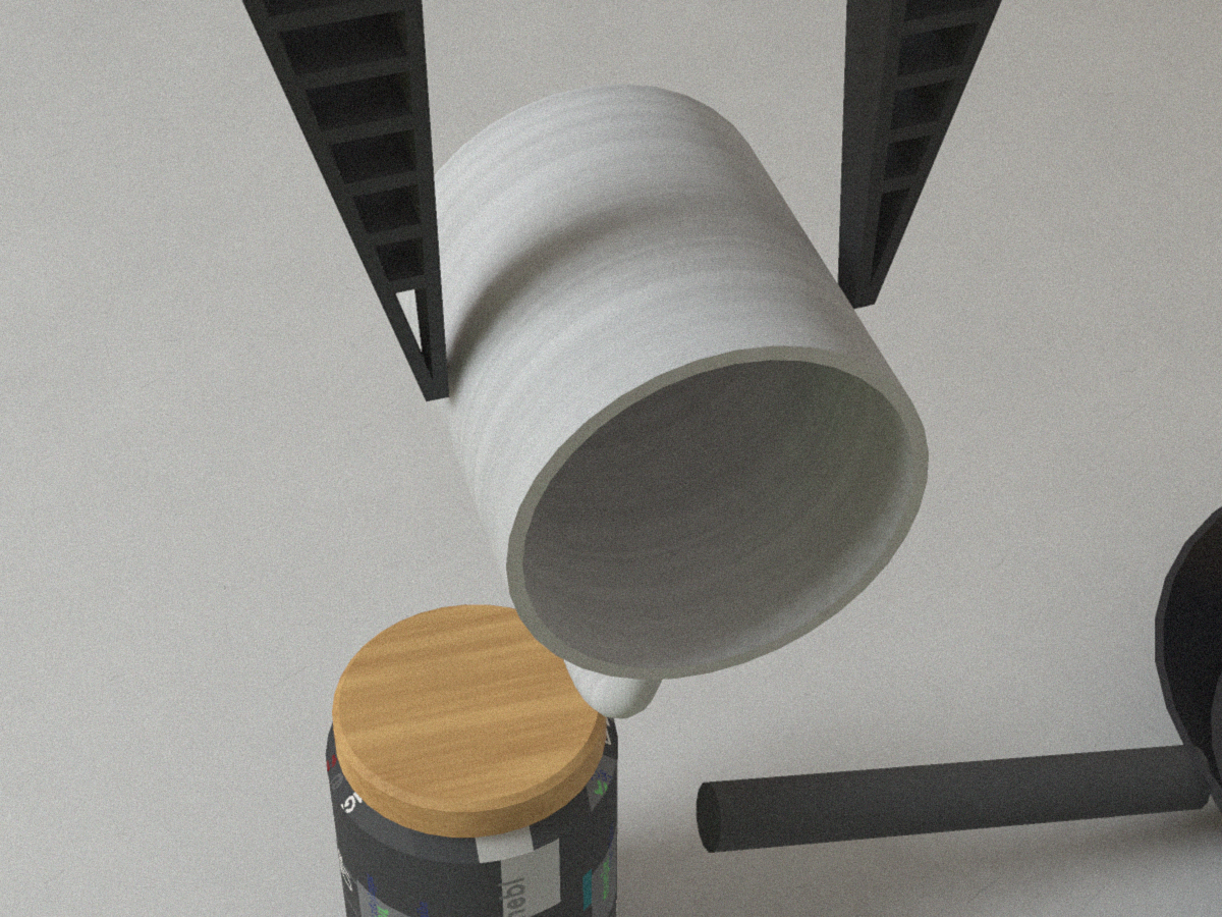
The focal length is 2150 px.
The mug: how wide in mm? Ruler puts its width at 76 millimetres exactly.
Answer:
76 millimetres
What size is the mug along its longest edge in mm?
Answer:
114 millimetres
